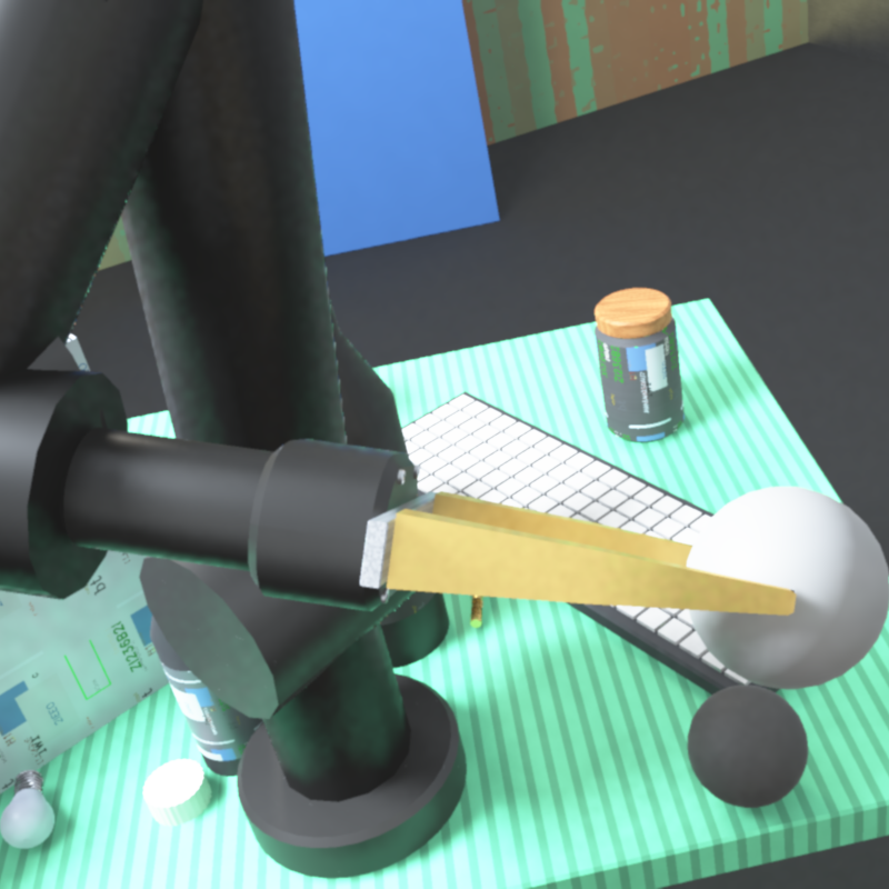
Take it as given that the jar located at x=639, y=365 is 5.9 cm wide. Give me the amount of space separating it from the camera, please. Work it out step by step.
Actual size ~ 5.9 cm (your figure)
Edges: (599, 369), (679, 362)
Apparent size = sqrt((679 - 599)**2 + (369 - 362)**2) = 80 px
Focal length ~ 1190 px
Depth = focal length * actual size / apparent size = 1190 * 5.9 / 80 = 87.8 cm
